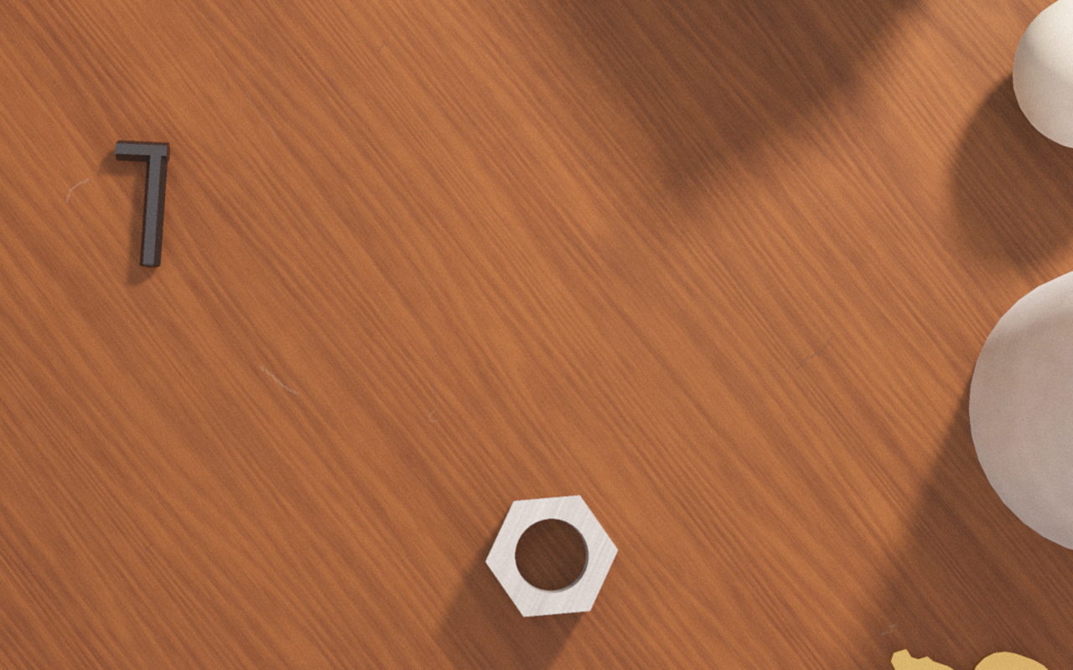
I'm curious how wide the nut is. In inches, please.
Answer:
The nut: about 1.3 inches.
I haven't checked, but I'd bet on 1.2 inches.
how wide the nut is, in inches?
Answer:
1.3 inches wide.
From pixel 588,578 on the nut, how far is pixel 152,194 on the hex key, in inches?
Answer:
6.6 inches or so.
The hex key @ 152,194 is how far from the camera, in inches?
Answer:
19.9 inches, roughly.
